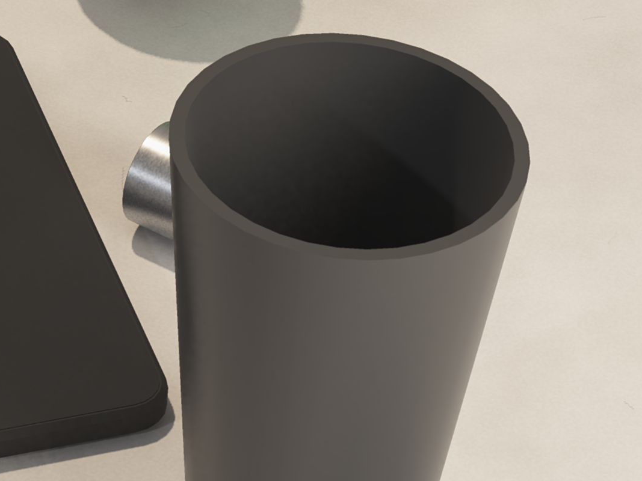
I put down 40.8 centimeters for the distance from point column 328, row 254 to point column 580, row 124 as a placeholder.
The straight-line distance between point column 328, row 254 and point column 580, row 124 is 23.5 centimeters.
